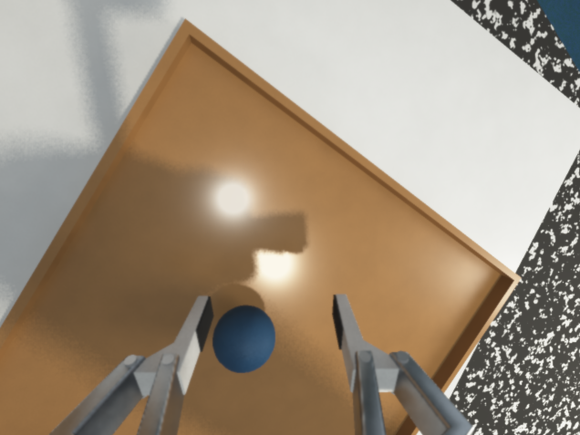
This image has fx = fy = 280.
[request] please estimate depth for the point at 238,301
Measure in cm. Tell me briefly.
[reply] 19.2 centimetres or so.
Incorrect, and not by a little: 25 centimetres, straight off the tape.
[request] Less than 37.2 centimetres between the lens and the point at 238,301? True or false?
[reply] true
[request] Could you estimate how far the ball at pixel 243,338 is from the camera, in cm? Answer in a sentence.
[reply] It's 20.6 centimetres away.
